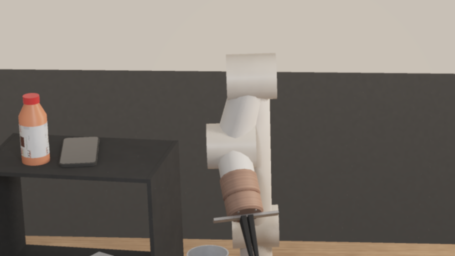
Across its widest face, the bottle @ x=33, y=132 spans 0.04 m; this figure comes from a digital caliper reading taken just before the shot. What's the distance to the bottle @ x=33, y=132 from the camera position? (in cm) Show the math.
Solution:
Physical size ≈ 4.0 cm, as given
Edges: (19, 130), (47, 128)
Size in the image = sqrt((47 - 19)^2 + (130 - 128)^2) = 28 px
Focal length ≈ 1560 px
Distance = focal length * physical size / size in the image = 1560 * 4.0 / 28 = 222.9 cm
